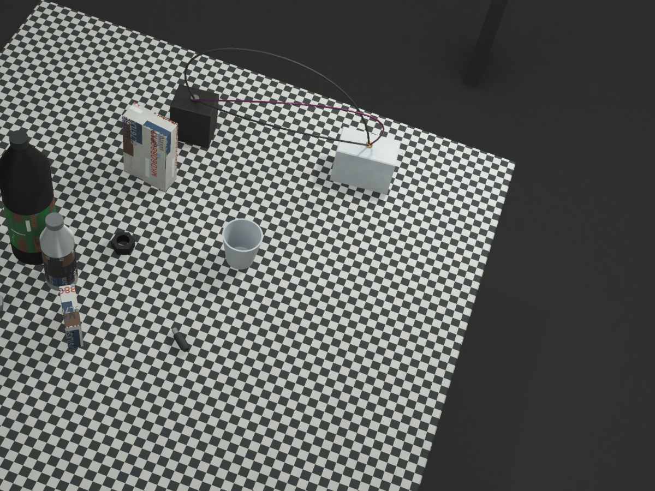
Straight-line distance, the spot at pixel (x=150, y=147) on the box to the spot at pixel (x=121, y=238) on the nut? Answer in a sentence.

The distance is about 0.18 metres.

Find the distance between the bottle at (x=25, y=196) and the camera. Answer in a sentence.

It's about 1.74 metres away.

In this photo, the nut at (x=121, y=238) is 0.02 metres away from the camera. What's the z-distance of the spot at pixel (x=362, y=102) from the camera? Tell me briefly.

Estimated at 3.11 metres.

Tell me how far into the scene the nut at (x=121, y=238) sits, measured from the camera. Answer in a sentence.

I think there's been a mix-up: it looks like 1.95 metres, not 0.02 metres.

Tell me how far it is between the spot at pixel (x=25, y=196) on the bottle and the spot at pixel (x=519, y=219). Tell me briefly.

About 1.59 metres, straight-line.

